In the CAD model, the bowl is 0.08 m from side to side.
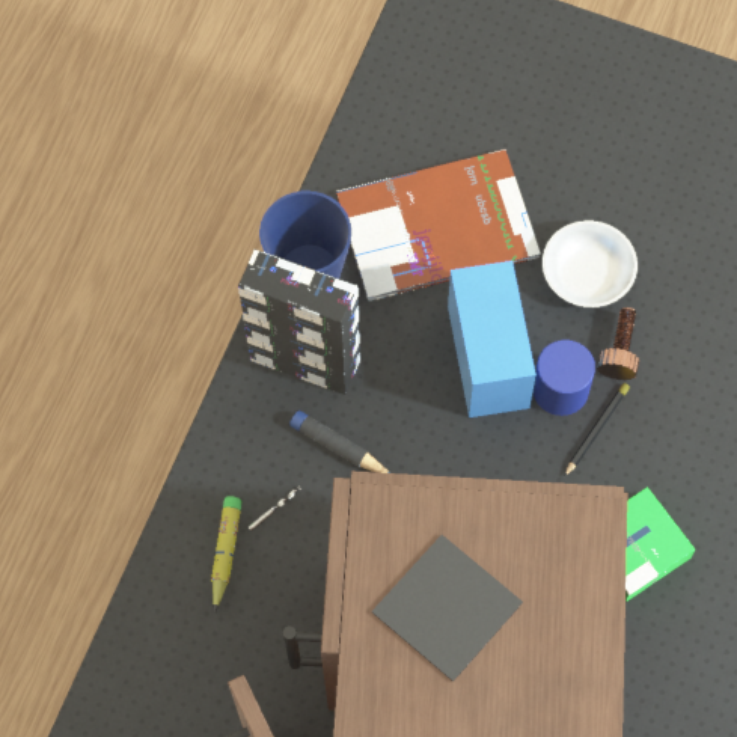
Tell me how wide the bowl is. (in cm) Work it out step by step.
Physical size: about 8.0 cm, as given
Answer: 8.0 cm
